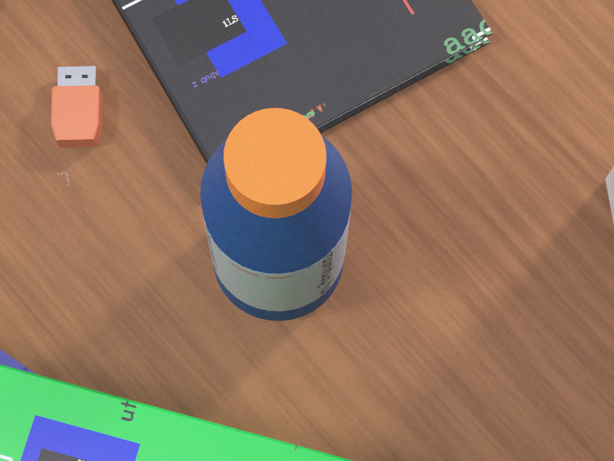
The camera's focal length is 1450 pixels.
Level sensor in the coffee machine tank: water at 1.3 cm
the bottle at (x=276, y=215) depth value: 42.8 cm
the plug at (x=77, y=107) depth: 53.1 cm
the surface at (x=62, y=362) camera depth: 51.4 cm
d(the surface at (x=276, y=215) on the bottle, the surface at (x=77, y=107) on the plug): 13.4 cm
